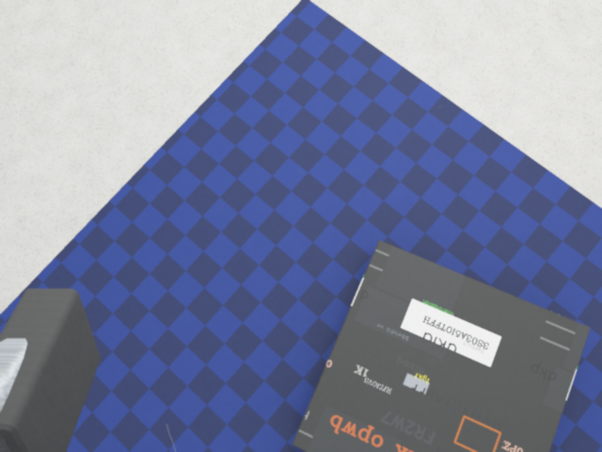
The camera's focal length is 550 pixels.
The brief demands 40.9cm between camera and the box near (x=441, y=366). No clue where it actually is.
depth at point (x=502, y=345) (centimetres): 36.6
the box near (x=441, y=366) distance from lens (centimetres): 36.5
